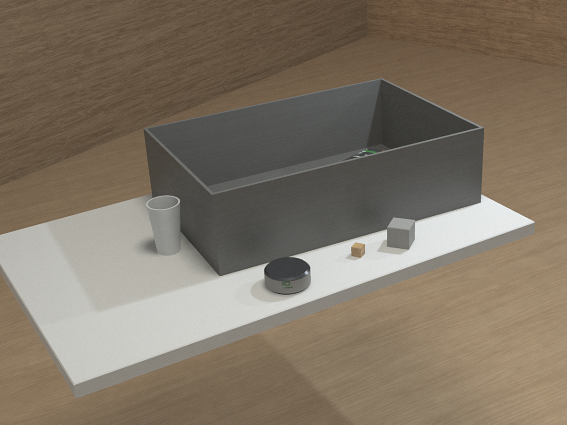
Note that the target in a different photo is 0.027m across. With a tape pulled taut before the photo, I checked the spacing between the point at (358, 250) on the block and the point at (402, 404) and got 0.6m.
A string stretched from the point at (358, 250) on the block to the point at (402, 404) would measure 0.6m.
